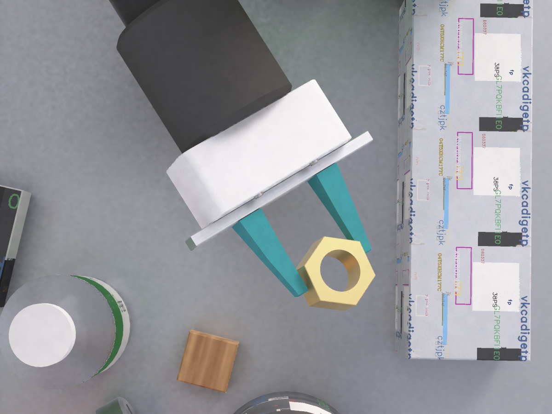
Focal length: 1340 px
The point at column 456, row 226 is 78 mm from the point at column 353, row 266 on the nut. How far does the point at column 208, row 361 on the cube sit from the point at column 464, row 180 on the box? 175 mm.
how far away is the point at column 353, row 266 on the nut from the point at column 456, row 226 78 mm.
